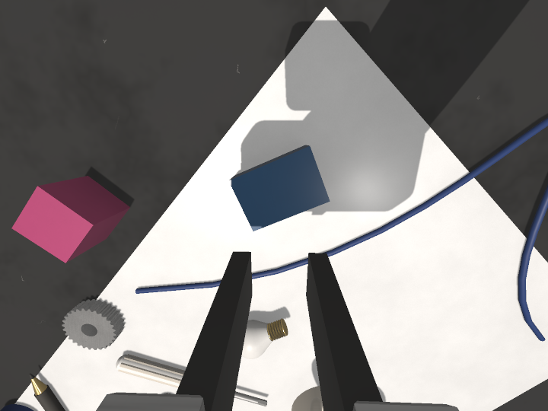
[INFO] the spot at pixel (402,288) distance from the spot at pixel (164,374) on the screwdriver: 0.234 metres.
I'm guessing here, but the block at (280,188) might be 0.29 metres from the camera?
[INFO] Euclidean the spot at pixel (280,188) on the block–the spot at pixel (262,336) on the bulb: 0.125 metres.
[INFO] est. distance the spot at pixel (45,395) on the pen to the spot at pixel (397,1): 0.449 metres.
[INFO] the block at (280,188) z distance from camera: 0.145 metres.
